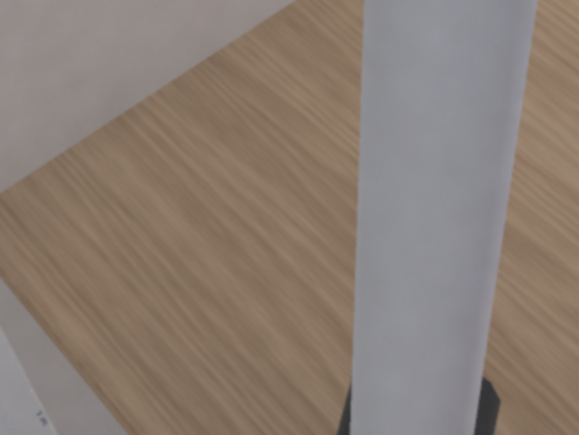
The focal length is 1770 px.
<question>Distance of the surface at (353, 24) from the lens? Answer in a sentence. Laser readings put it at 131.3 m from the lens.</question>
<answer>I think there's been a mix-up: it looks like 131.3 centimetres, not 131.3 m.</answer>
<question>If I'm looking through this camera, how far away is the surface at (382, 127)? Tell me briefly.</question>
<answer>64.5 centimetres, roughly.</answer>
